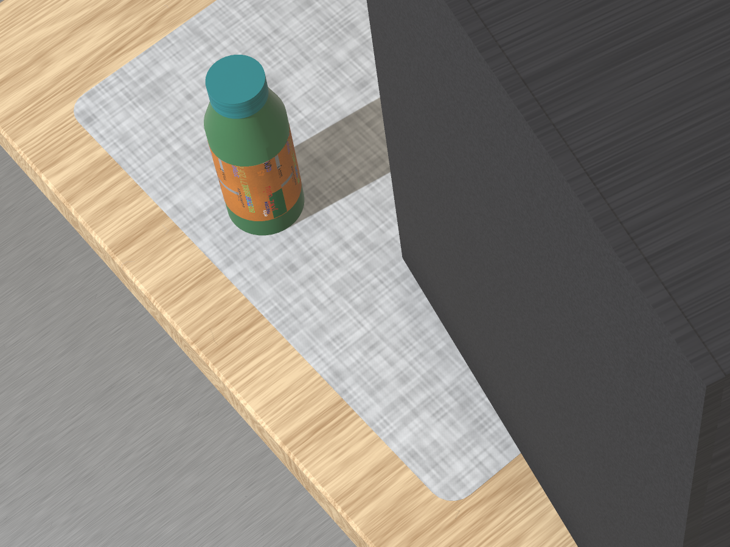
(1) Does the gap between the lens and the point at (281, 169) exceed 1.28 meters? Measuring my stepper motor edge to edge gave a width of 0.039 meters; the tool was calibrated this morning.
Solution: No.
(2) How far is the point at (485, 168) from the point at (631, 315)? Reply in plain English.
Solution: Straight line: 0.124 meters.
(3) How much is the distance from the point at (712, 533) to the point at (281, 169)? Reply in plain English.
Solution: Close to 0.285 meters.
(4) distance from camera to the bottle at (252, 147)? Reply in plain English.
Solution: Somewhere near 0.979 meters.
